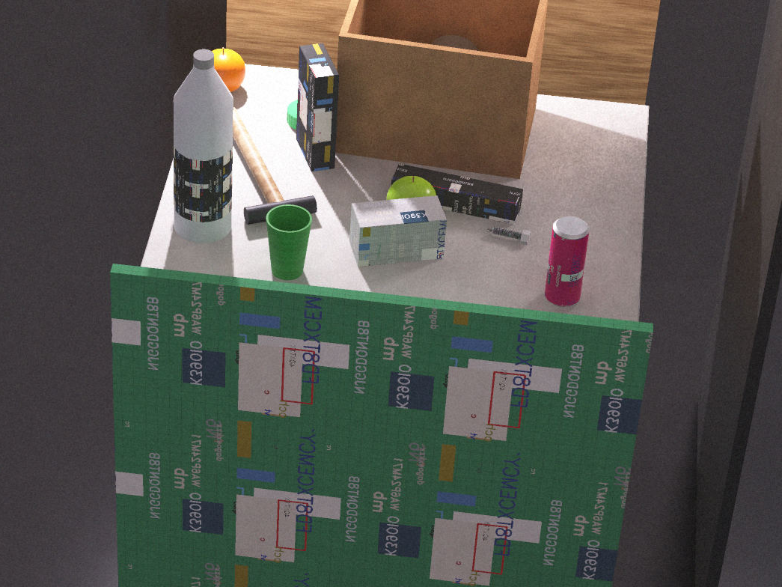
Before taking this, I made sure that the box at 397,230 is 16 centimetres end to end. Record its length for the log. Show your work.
Actual size ≈ 16.0 cm (from the question)
There's nothing to calculate: the length is 16.0 cm.
